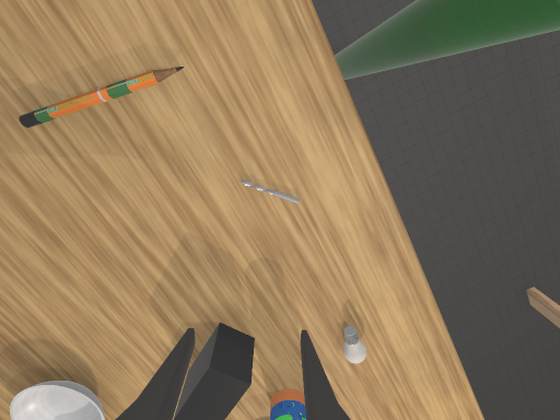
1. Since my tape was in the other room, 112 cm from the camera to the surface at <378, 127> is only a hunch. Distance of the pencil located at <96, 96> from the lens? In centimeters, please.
About 24.8 centimetres.
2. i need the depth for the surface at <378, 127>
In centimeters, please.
The depth is 113.5 centimetres.
